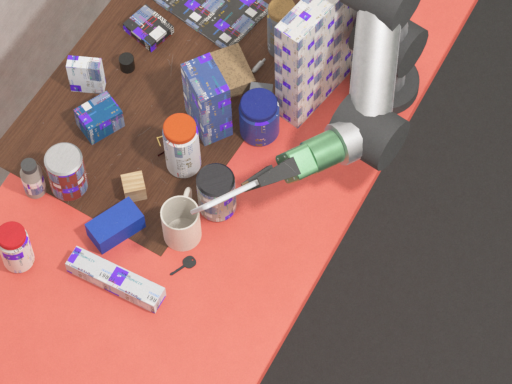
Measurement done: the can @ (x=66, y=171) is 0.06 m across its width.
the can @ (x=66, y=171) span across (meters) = 0.06
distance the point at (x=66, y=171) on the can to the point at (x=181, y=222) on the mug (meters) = 0.2
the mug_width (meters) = 0.06
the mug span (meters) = 0.09
